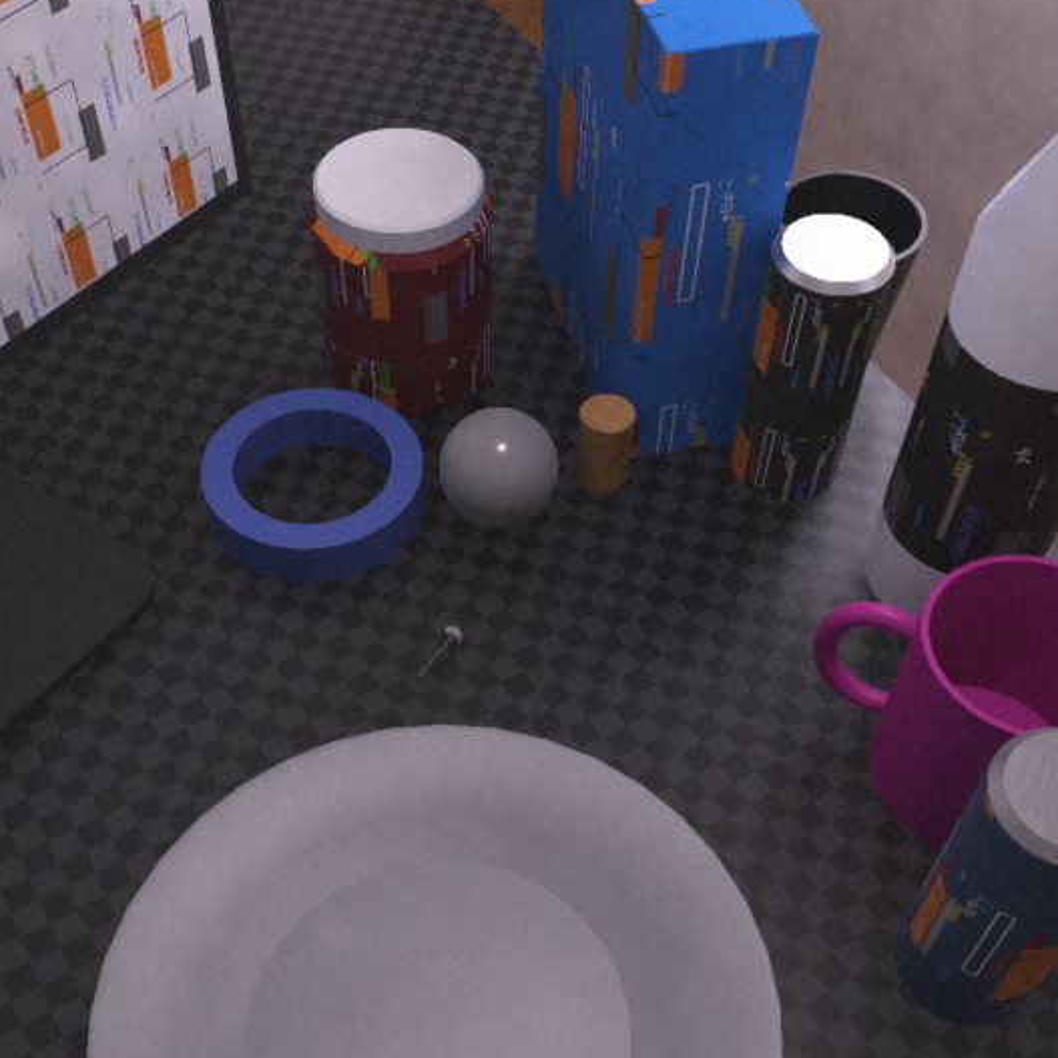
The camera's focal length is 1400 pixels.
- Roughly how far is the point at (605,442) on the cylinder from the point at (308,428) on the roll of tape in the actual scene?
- approx. 15.1cm
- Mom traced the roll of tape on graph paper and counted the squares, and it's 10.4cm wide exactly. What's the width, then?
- 10.4cm
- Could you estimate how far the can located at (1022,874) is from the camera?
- approx. 44.3cm
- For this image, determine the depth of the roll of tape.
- approx. 70.1cm
